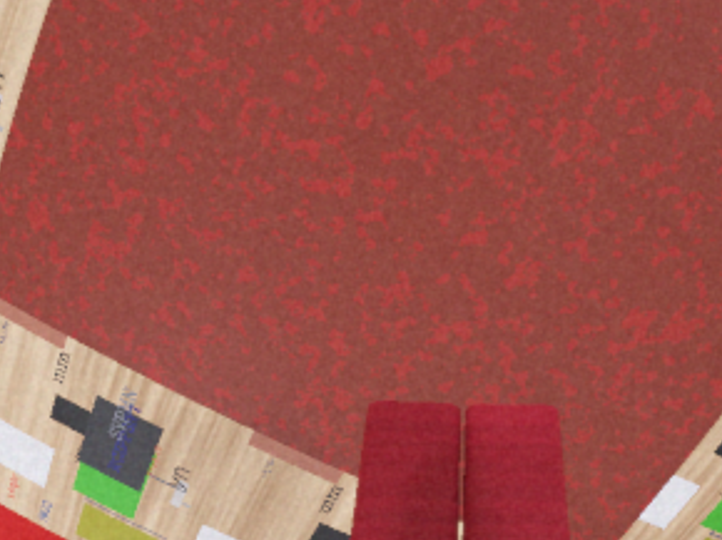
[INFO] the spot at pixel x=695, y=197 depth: 32.8 cm.
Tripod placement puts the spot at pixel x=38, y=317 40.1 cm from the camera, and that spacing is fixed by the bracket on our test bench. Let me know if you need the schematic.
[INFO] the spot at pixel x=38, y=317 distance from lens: 40.1 cm.
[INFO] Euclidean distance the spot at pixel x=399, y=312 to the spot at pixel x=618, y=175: 11.4 cm.
